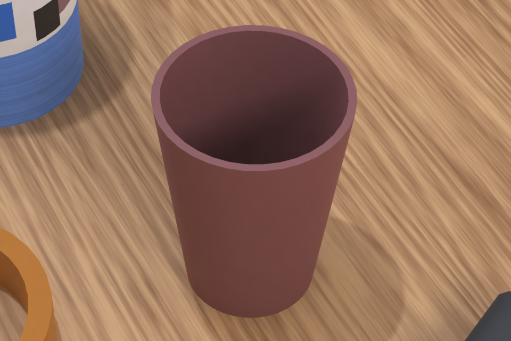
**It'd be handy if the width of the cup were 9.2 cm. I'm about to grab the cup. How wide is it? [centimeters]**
6.5 cm.

